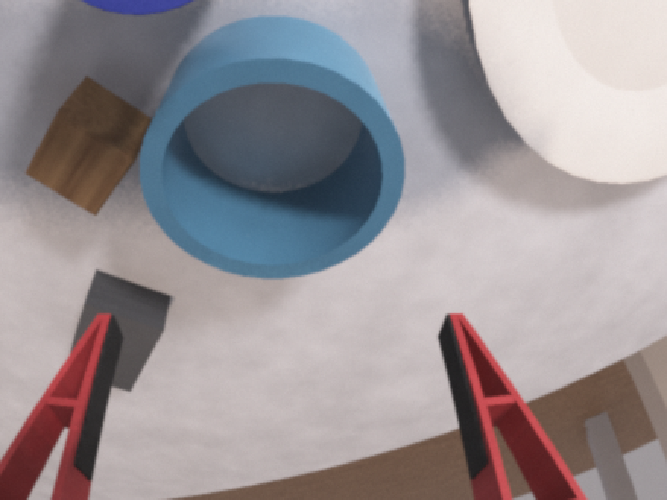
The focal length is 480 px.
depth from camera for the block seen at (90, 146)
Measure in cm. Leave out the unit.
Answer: 15.7
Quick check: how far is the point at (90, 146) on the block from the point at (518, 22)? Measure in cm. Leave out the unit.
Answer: 16.8
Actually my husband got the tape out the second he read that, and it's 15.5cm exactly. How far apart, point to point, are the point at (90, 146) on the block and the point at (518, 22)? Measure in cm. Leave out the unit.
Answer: 15.5
